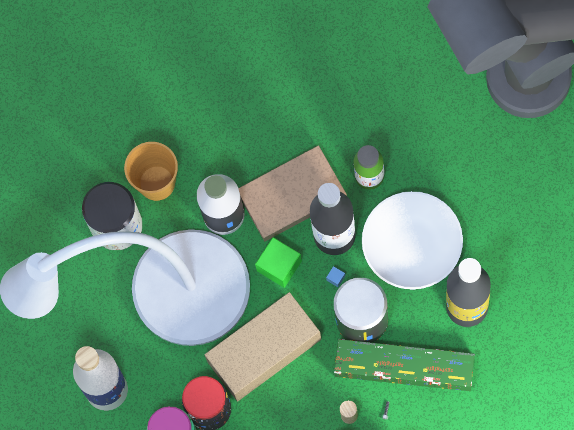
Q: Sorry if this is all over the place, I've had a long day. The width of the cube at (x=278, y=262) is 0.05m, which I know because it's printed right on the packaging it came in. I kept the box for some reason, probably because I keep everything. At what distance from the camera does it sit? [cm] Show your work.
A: True size ≈ 5.0 cm (given)
Opposite edges: (263, 252), (294, 272)
Apparent size = √((294 - 263)² + (272 - 252)²) = 37 px
Focal length ≈ 2680 px
Depth = focal length · true size / apparent size = 2680 · 5.0 / 37 = 362.2 cm
